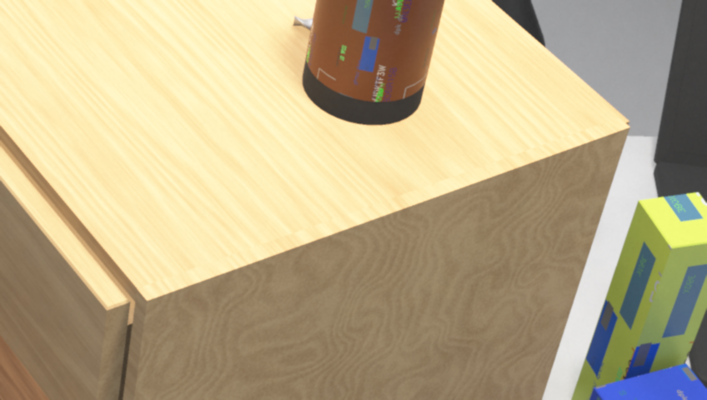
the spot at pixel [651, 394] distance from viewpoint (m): 1.213
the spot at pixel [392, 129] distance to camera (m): 0.971
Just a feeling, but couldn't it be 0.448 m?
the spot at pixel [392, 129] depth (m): 0.971
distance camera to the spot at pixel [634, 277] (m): 1.208
